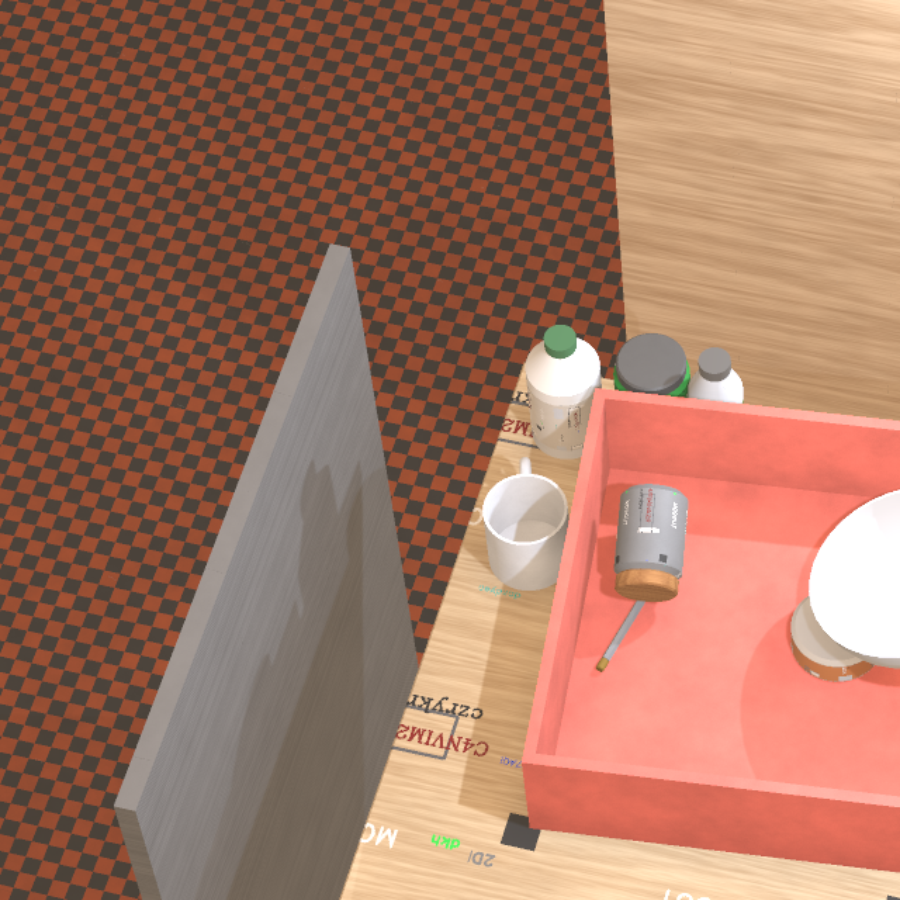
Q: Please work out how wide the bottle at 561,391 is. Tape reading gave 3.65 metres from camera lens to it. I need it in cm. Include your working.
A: Distance from the camera ≈ 365.0 cm (given)
Endpoints: (528, 392), (594, 392)
Apparent span = 594 - 528 = 66 px
Focal length ≈ 3910 px
Physical span = distance from the camera × apparent span / focal length = 365.0 × 66 / 3910 = 6.2 cm
